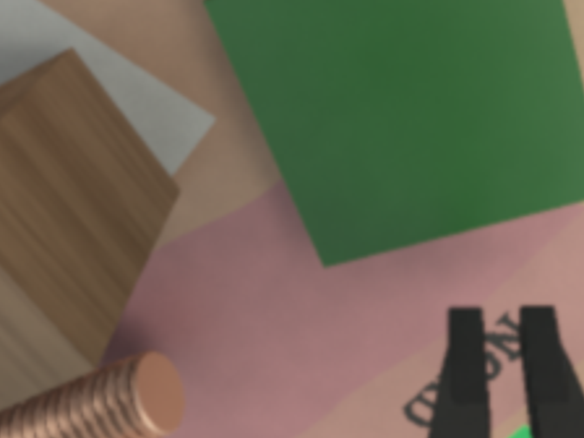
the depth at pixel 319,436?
It's 230 millimeters away.
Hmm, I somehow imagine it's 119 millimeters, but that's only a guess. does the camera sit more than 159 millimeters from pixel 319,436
Yes.
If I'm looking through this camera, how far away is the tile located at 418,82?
The tile located at 418,82 sits about 164 millimeters away.
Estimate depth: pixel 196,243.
Pixel 196,243 sits about 201 millimeters away.
